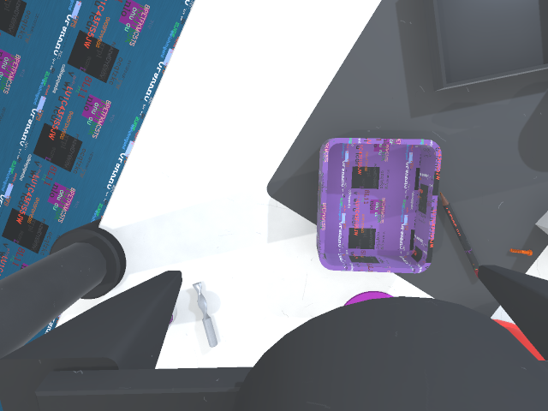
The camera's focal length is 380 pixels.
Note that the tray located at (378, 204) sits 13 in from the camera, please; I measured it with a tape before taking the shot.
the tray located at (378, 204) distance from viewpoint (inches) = 13
